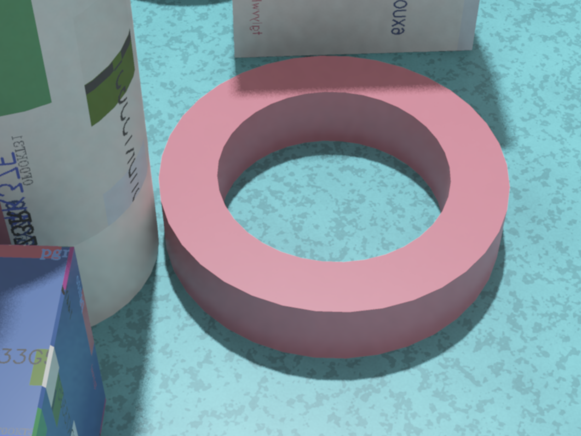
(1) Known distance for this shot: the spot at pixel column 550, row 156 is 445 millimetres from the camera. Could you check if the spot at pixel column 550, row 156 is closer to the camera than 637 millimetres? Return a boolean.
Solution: True
